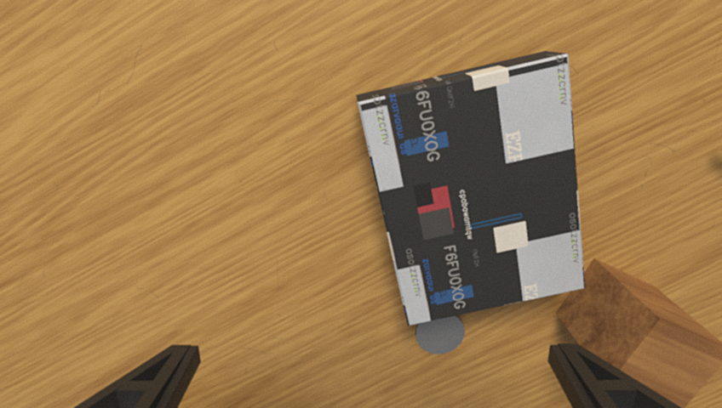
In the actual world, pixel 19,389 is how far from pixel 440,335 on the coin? 208 millimetres
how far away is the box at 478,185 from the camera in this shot 188 millimetres
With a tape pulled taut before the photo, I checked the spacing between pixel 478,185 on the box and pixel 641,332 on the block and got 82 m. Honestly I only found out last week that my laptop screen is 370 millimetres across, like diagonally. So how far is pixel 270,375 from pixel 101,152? 130 millimetres
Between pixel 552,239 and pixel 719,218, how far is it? 89 millimetres
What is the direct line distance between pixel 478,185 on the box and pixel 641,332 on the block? I think there's been a mix-up: it looks like 82 millimetres, not 82 m.
